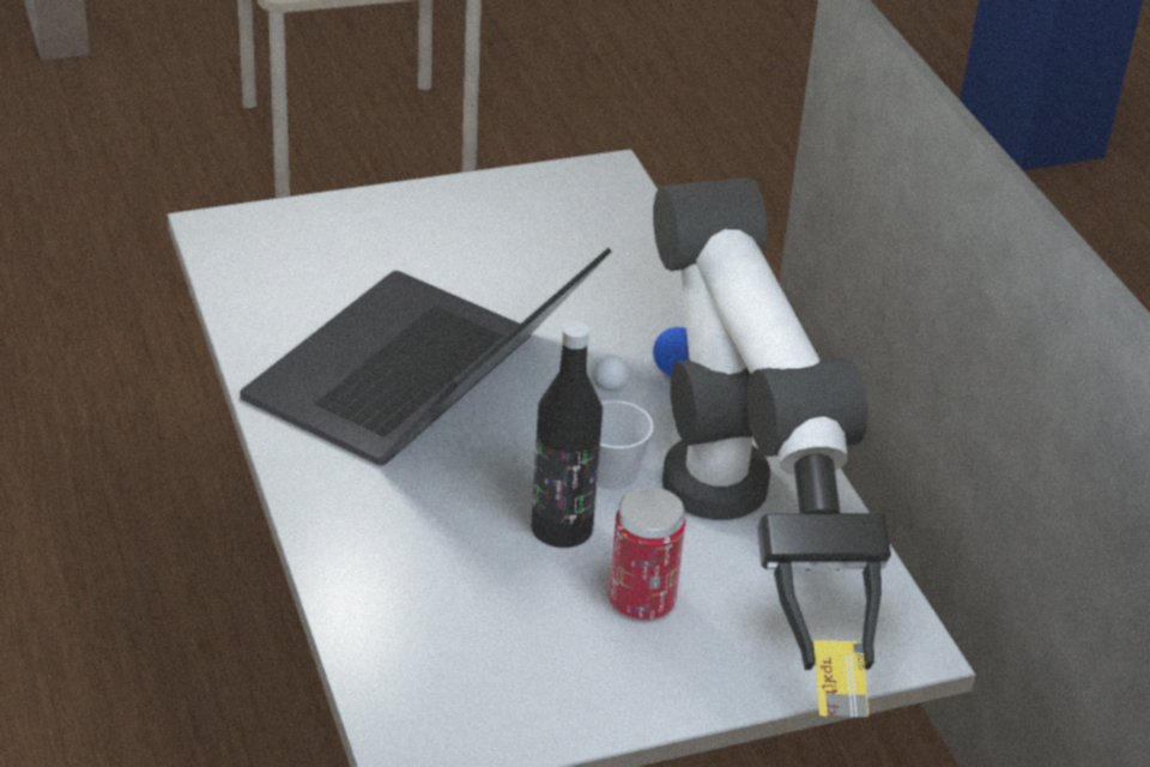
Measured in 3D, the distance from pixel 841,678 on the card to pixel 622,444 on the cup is 0.51 m.
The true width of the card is 0.05 m.
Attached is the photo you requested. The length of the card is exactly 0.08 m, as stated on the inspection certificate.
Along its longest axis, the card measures 0.08 m.
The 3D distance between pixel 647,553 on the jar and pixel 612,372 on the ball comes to 0.41 m.
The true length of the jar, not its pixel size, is 0.15 m.
